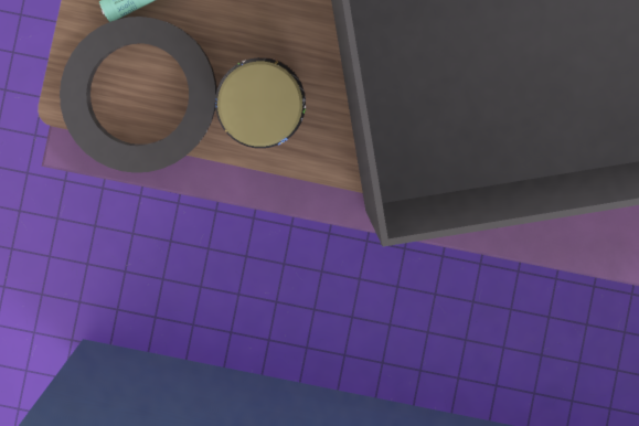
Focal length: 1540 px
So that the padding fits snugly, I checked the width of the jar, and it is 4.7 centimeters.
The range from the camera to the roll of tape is 88 centimeters.
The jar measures 4.7 centimeters across.
